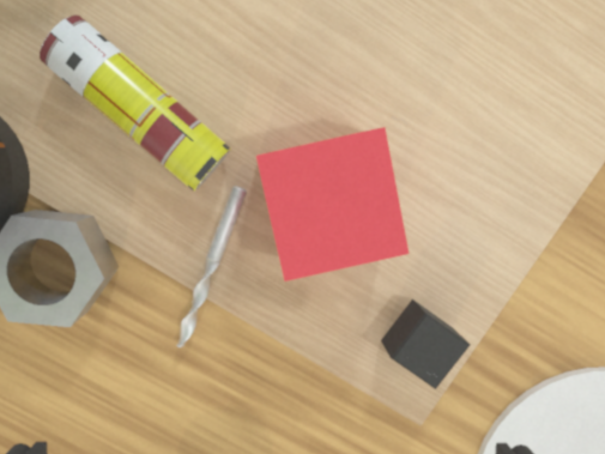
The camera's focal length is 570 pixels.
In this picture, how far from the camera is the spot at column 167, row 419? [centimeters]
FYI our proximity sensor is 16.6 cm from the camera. About 23.2 cm.
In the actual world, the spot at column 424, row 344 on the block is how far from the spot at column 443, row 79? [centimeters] That's roughly 10 cm.
